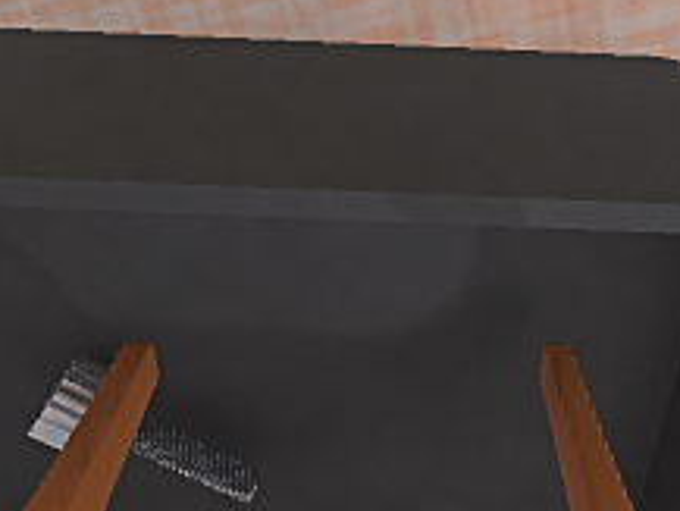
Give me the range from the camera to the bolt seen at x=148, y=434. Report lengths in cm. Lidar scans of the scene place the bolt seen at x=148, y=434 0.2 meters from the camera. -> 20 cm
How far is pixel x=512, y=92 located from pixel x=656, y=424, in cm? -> 12.9 cm
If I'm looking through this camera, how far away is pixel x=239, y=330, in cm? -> 19.4 cm
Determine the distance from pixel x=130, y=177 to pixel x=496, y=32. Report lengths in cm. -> 8.9 cm
